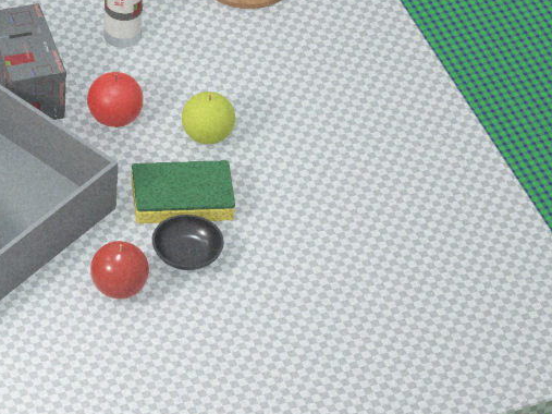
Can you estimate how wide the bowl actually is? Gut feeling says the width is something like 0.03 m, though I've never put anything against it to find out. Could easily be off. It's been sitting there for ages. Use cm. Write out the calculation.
Distance ≈ 371.4 cm
Edge pixels: (152, 242), (223, 242)
Size in pixels = 223 - 152 = 71 px
Focal length ≈ 3290 px
True size = distance · size in pixels / focal length = 371.4 · 71 / 3290 = 8.0 cm
